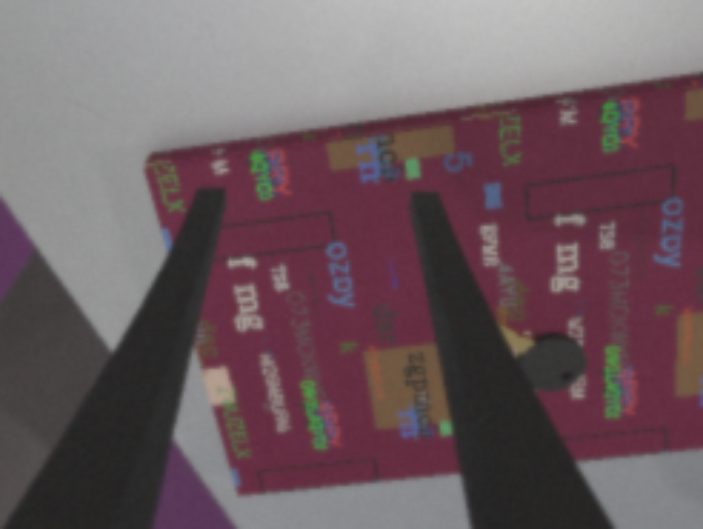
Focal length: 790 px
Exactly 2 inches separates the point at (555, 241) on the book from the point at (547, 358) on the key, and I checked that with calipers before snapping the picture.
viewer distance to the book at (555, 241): 12 inches
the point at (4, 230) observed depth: 60 inches
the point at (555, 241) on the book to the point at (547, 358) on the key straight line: 2 inches
